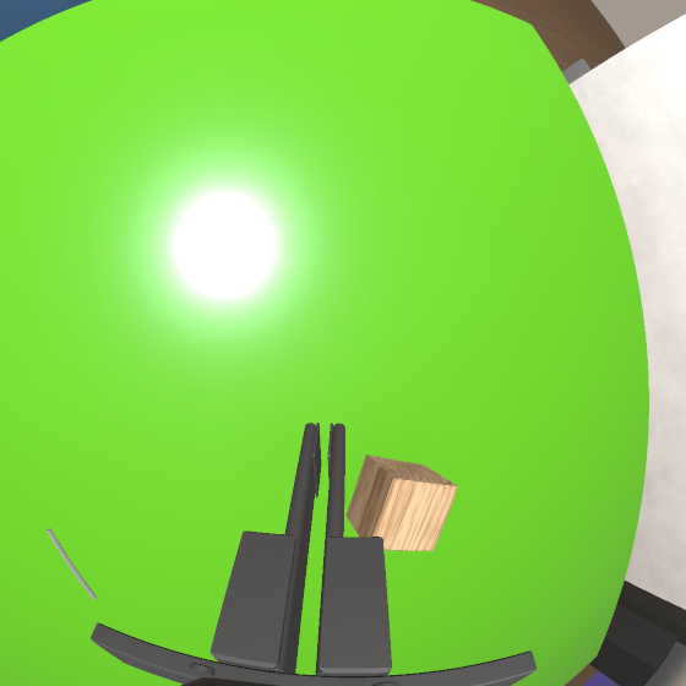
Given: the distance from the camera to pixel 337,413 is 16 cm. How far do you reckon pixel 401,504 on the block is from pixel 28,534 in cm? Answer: 20.6 cm.
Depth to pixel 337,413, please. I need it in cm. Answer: 16 cm.
